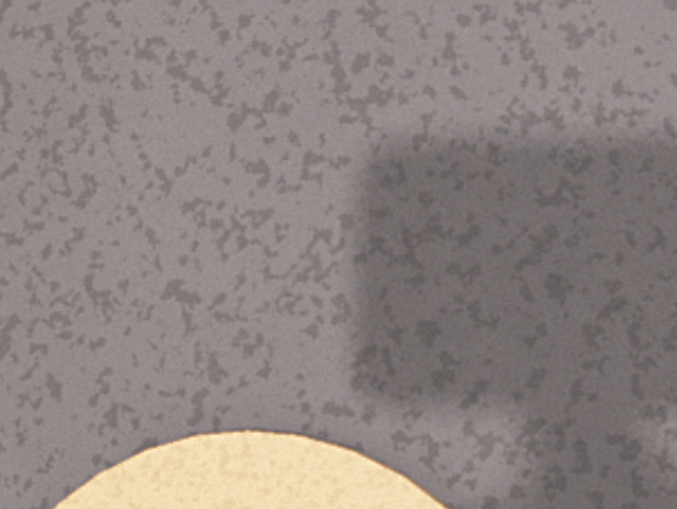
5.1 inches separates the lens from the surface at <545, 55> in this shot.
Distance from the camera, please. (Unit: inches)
5.1 inches

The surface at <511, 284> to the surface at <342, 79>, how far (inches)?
about 1.4 inches

